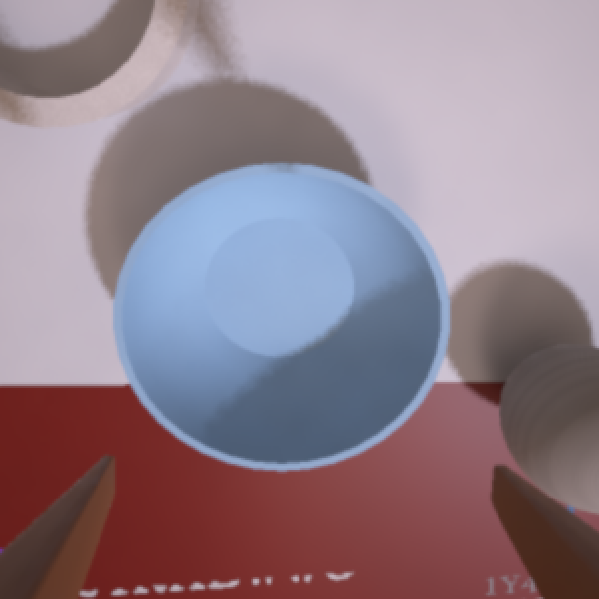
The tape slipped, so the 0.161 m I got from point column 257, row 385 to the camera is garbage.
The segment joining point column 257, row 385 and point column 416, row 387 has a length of 0.063 m.
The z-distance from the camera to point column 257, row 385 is 0.214 m.
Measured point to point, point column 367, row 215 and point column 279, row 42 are 0.069 m apart.
